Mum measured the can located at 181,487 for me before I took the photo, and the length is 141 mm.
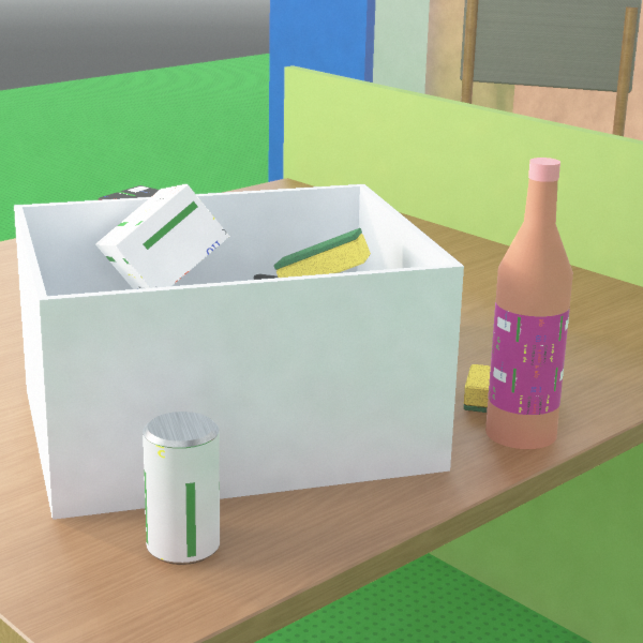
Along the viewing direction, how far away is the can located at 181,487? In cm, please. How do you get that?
Actual size ~ 14.1 cm (as stated)
Opposite edges: (180, 411), (184, 564)
Apparent size = sqrt((184 - 180)**2 + (564 - 411)**2) = 153 px
Focal length ~ 1280 px
Distance = focal length * actual size / apparent size = 1280 * 14.1 / 153 = 118.0 cm
